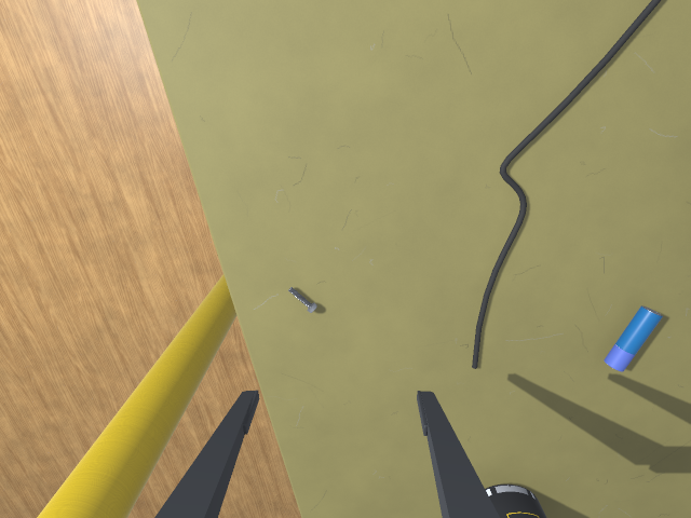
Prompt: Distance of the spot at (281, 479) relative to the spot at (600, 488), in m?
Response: Straight-line distance, the spot at (600, 488) to the spot at (281, 479): 1.288 m.

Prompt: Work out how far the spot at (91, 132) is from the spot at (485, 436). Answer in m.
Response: The segment joining the spot at (91, 132) and the spot at (485, 436) has a length of 1.135 m.

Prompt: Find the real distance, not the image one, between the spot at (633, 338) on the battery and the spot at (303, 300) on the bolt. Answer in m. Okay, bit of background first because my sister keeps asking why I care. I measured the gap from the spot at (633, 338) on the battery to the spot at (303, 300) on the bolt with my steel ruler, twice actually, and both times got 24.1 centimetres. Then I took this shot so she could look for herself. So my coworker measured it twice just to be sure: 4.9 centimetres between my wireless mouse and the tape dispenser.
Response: Measured point to point, the spot at (633, 338) on the battery and the spot at (303, 300) on the bolt are 0.241 m apart.

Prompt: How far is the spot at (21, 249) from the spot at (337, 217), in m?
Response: Measured in 3D, the distance from the spot at (21, 249) to the spot at (337, 217) is 1.251 m.

